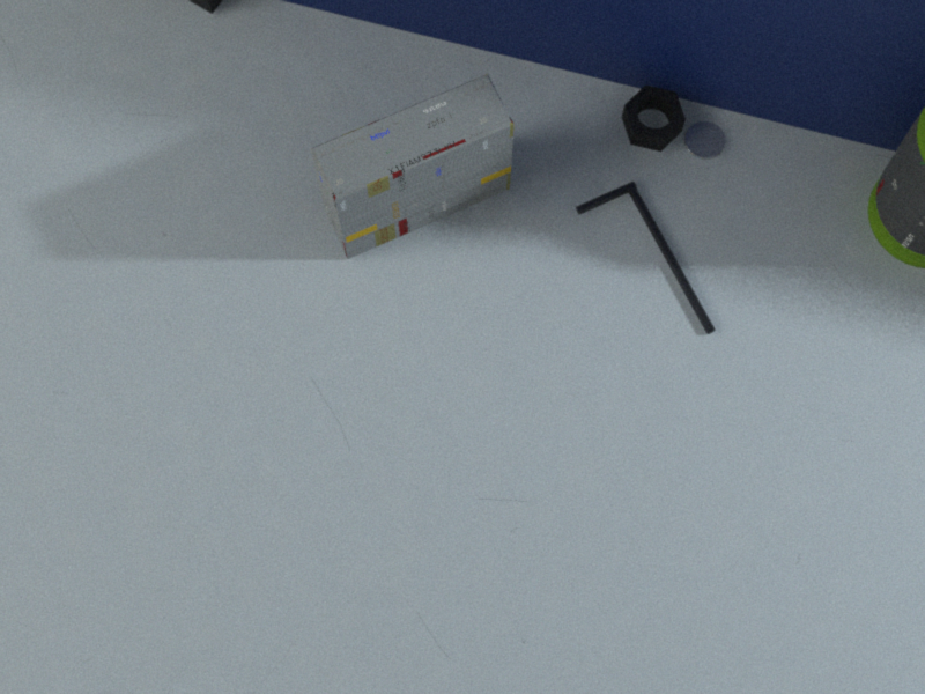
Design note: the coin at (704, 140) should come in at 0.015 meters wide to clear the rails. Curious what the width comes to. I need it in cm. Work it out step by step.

Depth ≈ 71.6 cm
Edge pixels: (685, 140), (725, 140)
Span in the image = 725 - 685 = 40 px
Focal length ≈ 1510 px
Physical span = depth × span in the image / focal length = 71.6 × 40 / 1510 = 1.9 cm
